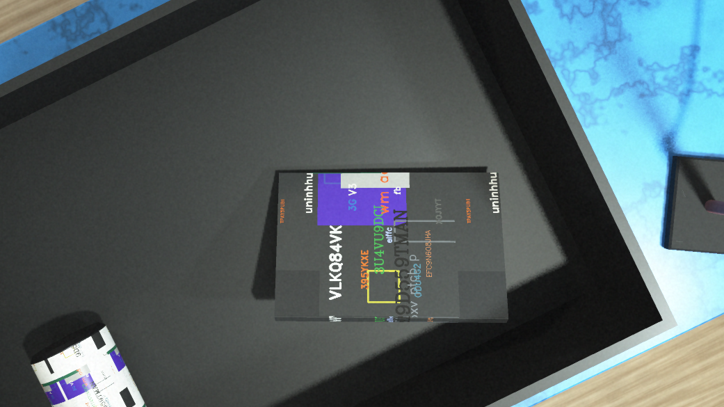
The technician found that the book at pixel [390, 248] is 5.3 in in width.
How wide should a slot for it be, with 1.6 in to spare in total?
6.9 in

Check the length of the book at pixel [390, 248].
7.6 in

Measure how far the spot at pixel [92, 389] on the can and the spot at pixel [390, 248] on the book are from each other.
11 in

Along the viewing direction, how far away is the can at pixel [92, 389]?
33.3 in

